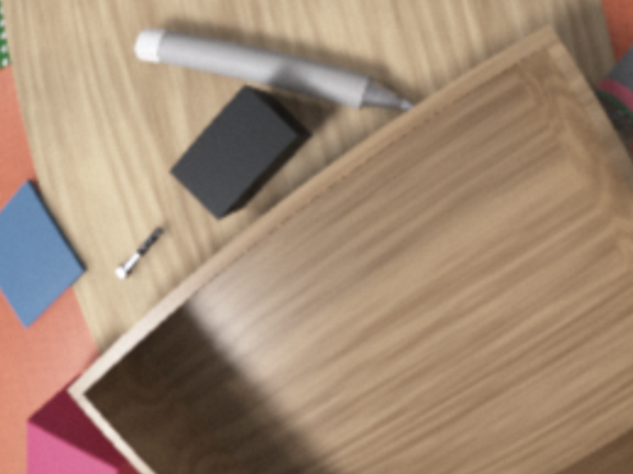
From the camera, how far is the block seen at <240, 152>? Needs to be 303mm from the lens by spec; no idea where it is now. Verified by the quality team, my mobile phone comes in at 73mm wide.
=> 218mm
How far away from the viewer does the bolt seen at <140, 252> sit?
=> 272mm
